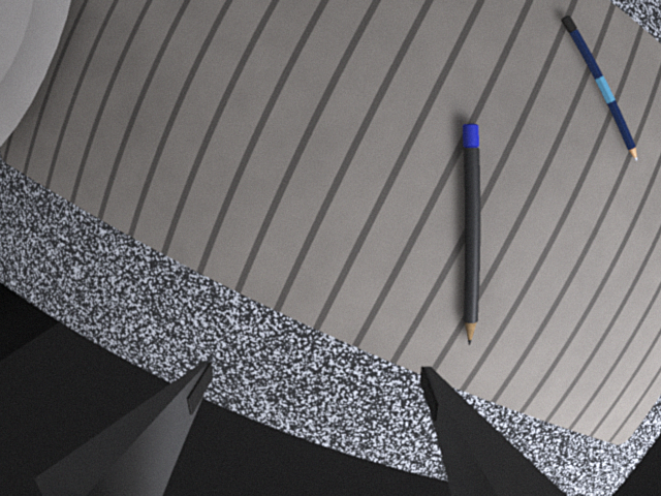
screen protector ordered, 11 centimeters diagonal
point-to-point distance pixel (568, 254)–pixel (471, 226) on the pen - 8 centimeters.
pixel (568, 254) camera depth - 24.6 centimeters.
